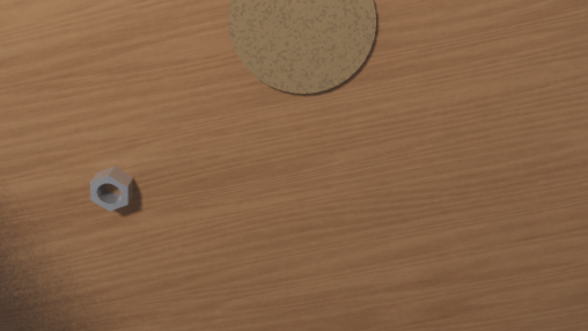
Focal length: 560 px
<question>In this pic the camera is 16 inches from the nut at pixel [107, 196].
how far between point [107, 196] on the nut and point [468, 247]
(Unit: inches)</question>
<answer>10.6 inches</answer>
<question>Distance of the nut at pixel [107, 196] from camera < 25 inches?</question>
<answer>yes</answer>
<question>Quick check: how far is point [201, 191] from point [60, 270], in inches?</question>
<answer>5.4 inches</answer>
